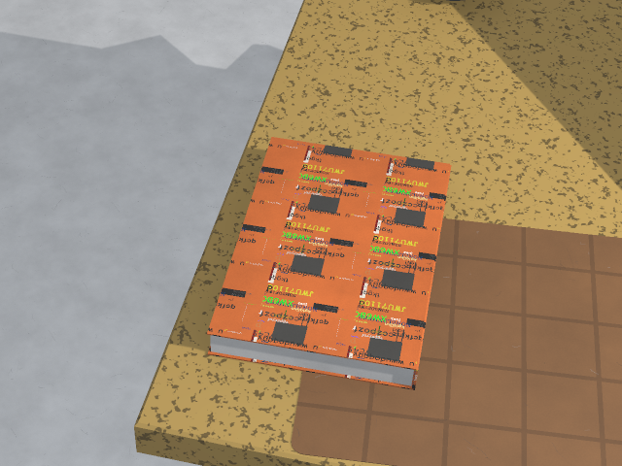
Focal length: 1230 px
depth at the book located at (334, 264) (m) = 0.78
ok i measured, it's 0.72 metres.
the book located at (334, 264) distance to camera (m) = 0.72
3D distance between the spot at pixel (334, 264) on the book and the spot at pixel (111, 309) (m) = 0.83
